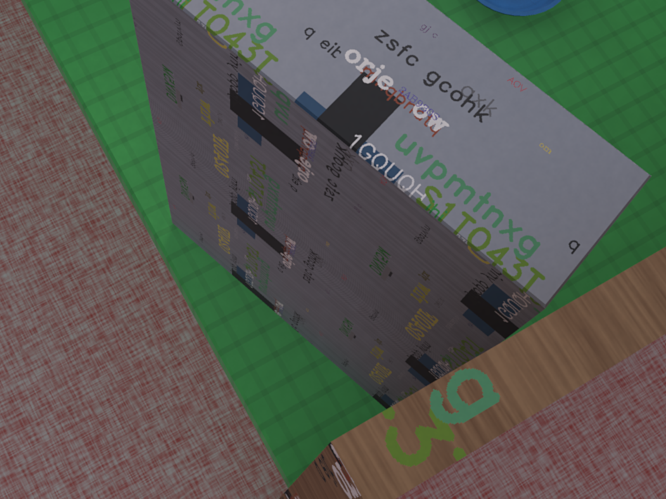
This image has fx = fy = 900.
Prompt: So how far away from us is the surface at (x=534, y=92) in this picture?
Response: Close to 30 cm.

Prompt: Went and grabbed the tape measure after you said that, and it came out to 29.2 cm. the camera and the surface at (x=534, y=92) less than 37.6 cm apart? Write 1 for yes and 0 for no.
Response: 1

